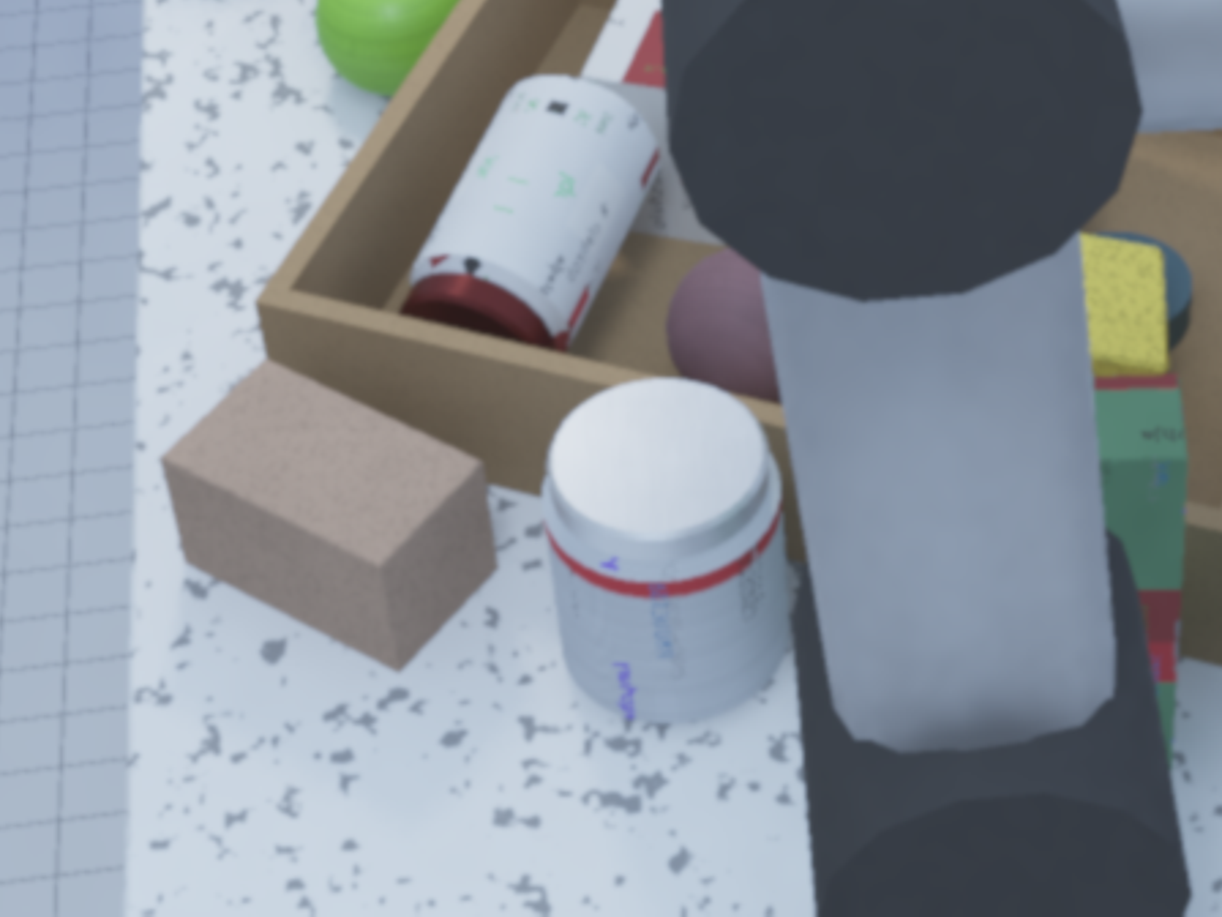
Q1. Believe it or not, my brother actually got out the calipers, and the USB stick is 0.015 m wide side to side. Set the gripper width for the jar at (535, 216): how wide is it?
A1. 0.07 m or so.

